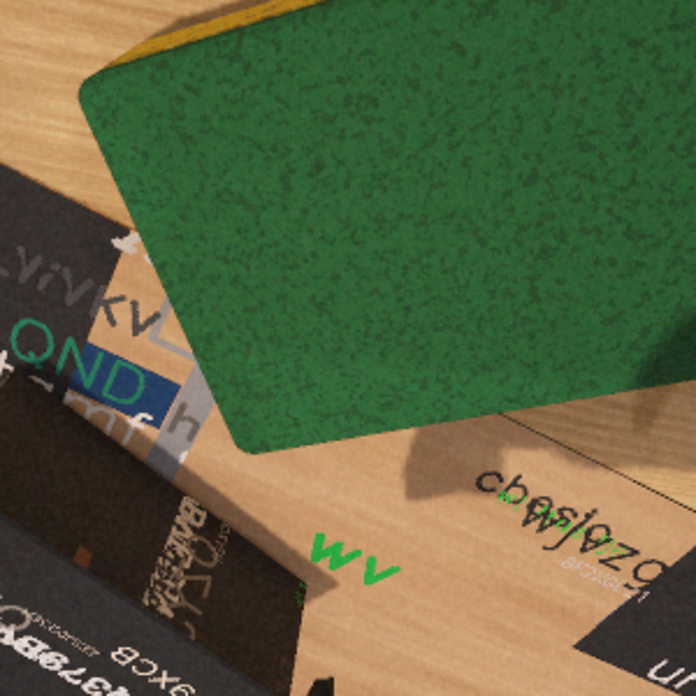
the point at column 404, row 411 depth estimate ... 141 millimeters
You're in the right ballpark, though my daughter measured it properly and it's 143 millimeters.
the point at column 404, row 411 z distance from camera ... 143 millimeters
